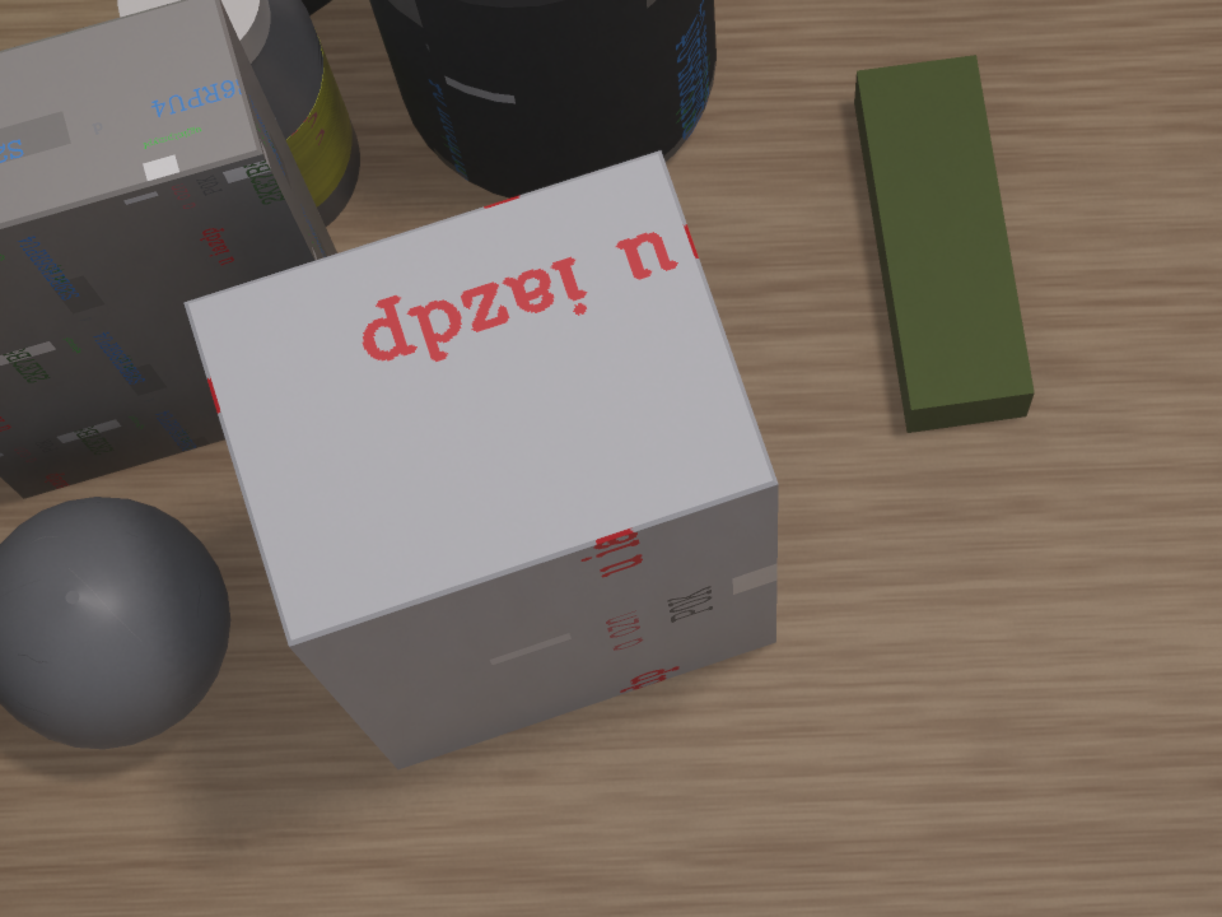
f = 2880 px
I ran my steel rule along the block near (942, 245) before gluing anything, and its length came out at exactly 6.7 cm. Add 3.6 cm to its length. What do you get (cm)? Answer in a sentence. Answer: Going by the figure you gave, it's 10.3 cm.
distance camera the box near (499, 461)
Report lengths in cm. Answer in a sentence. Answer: That's 39.9 cm.
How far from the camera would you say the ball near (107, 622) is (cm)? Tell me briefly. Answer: Depth: 47.2 cm.
